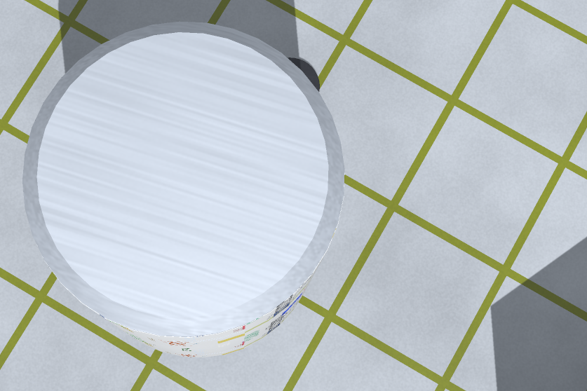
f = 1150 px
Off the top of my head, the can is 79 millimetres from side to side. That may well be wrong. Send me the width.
~73 millimetres
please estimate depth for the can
~259 millimetres
